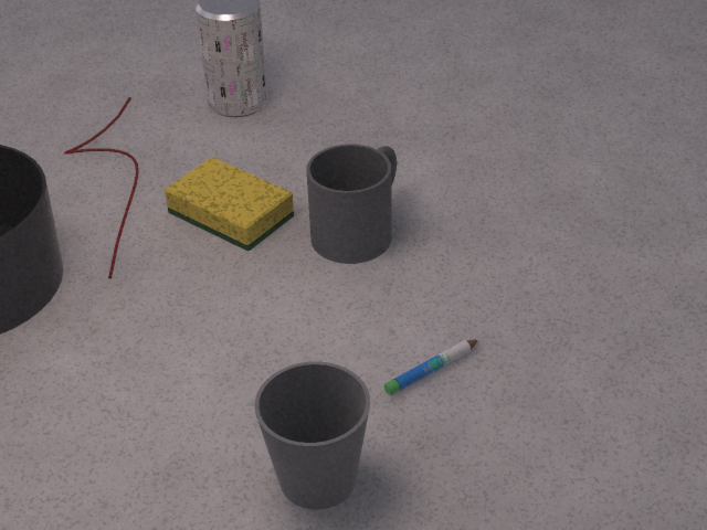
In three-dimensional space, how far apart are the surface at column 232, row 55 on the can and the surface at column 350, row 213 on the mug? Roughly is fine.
It's about 28 cm.
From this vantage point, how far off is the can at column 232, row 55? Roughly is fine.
122 cm from the camera.
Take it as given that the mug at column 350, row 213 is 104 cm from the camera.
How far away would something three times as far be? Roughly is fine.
It works out to 312 cm.
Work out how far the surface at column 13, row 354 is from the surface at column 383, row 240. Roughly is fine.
I get 34 cm.
